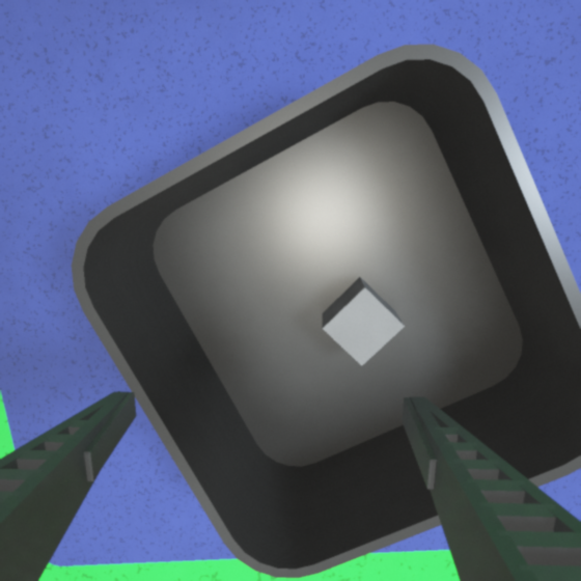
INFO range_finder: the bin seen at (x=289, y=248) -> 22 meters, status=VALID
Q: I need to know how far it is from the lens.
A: It looks closer to 0.257 meters, so I'd double-check that 22 meters.
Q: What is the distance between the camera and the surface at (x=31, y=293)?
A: About 0.274 meters
